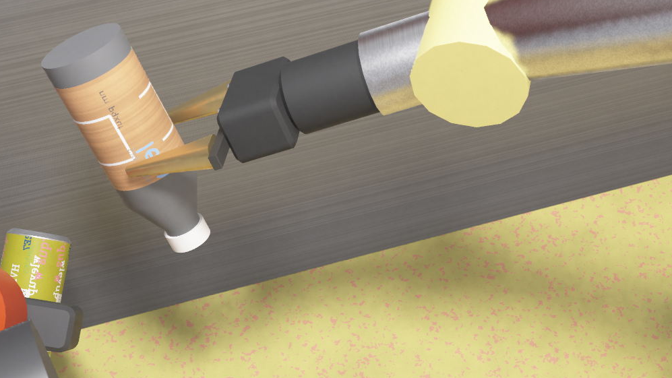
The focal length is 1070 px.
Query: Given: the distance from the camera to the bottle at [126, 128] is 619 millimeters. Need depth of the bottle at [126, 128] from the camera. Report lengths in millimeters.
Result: 619 millimeters
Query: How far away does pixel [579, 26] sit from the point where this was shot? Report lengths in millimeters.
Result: 516 millimeters
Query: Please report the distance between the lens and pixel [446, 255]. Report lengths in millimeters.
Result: 932 millimeters
